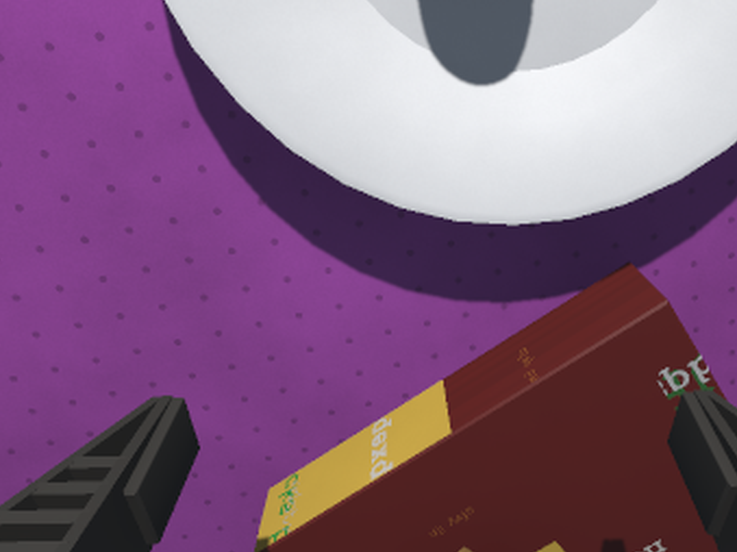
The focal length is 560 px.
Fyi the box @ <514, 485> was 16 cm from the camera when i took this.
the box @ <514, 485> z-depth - 16 cm
